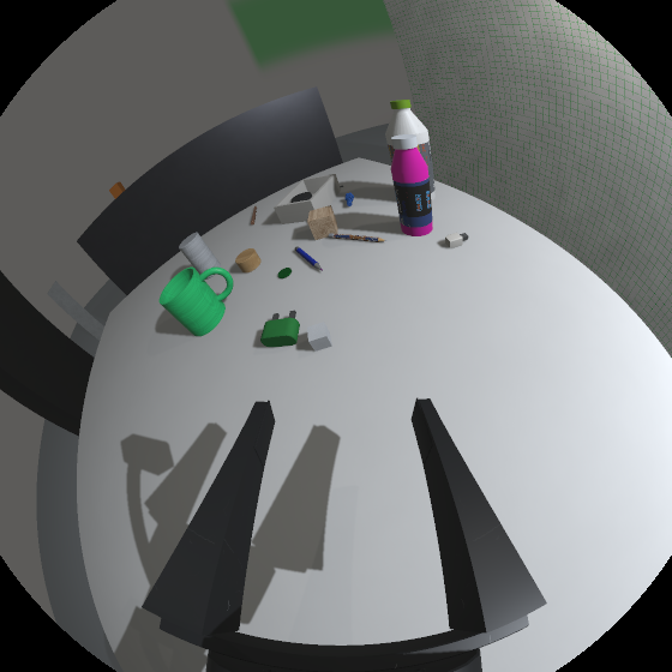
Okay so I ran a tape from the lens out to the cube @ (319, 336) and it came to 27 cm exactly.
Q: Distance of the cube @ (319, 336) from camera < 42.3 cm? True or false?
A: true
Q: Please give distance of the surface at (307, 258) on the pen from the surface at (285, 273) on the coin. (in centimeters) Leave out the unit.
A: 4.4
